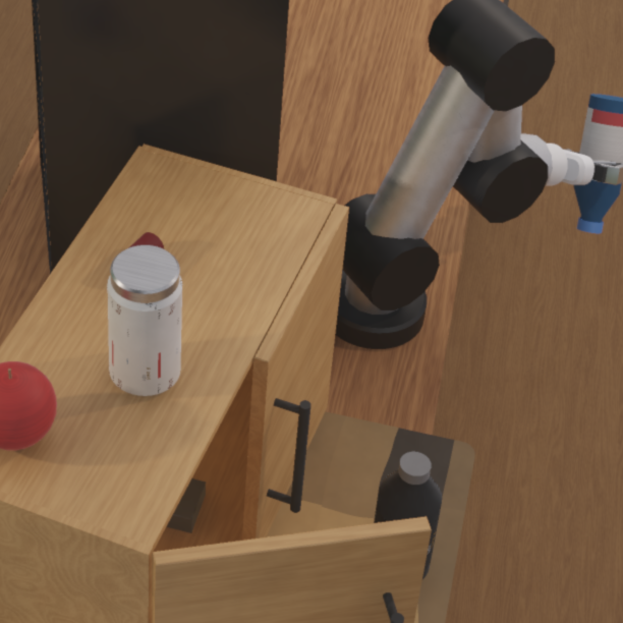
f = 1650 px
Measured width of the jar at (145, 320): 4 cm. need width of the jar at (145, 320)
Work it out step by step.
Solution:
Physical size ≈ 4.0 cm, as given
There's nothing to calculate: the width is 4.0 cm.
